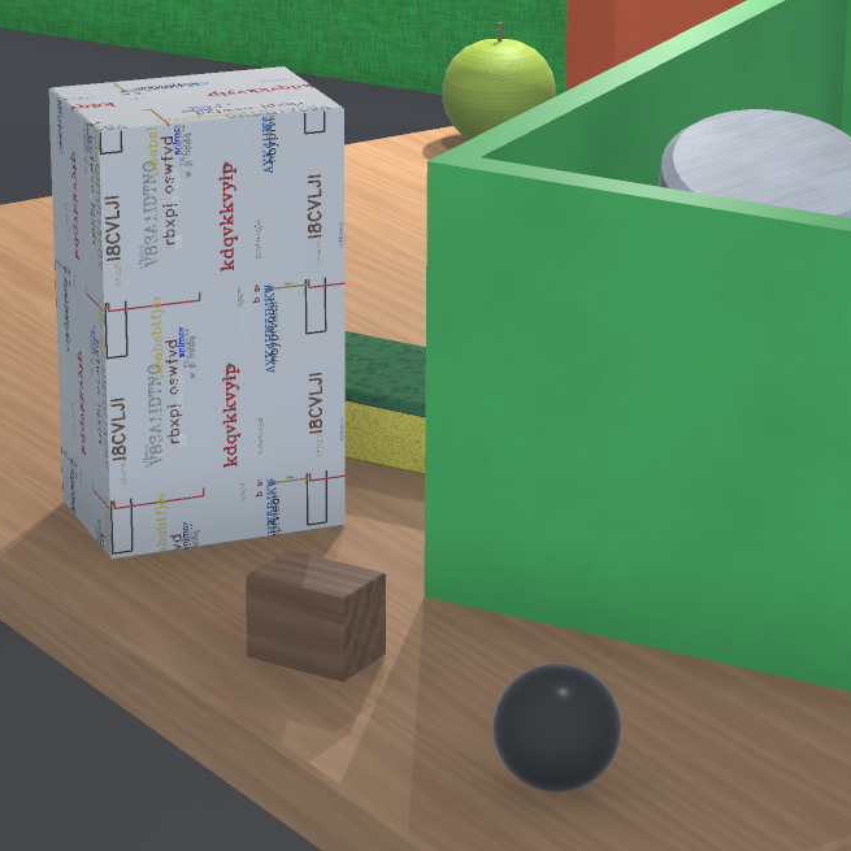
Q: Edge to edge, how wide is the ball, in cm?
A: approximately 4.2 centimetres
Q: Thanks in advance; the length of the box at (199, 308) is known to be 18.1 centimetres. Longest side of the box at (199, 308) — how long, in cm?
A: 18.1 centimetres
